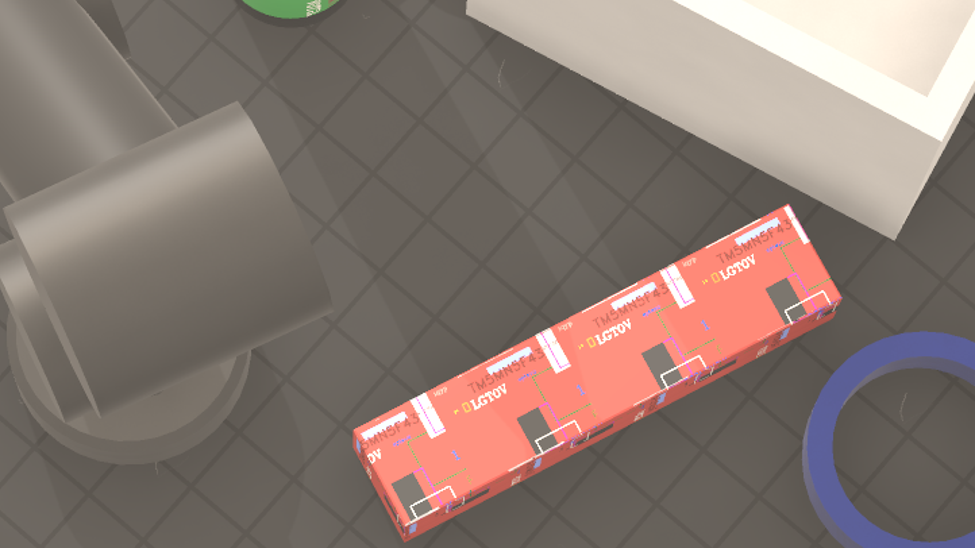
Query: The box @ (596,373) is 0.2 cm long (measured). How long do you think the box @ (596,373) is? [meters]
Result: That 0.2 cm doesn't fit this picture. I'd estimate 0.2 m.
